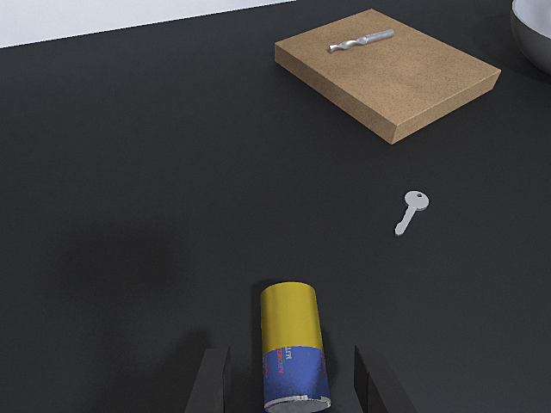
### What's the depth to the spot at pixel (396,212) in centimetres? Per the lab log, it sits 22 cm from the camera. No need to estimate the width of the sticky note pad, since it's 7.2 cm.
22 cm

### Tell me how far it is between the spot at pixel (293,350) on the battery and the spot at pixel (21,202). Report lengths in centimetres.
19.5 cm

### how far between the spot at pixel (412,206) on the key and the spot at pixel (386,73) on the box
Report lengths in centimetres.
12.3 cm

